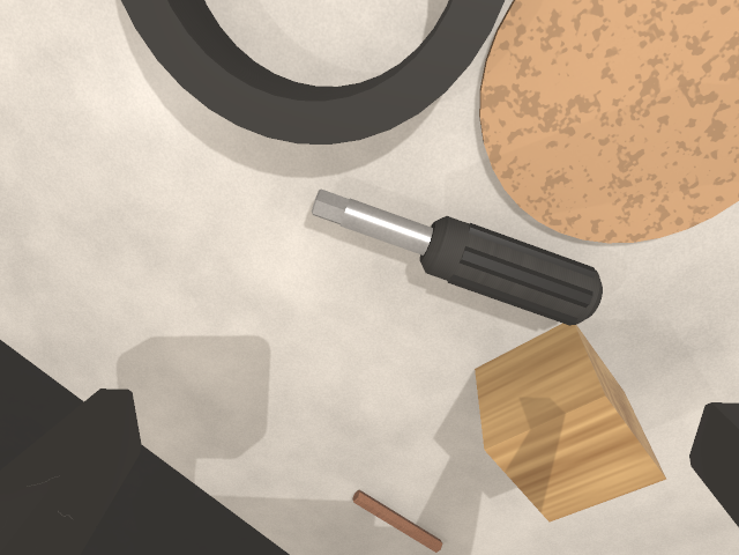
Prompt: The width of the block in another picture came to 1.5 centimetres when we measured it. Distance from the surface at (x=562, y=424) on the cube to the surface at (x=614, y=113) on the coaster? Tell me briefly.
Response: approx 9.3 centimetres

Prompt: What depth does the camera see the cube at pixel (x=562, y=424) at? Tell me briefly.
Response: 15.9 centimetres or so.

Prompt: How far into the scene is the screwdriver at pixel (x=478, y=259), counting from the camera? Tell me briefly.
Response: Roughly 15.8 centimetres.

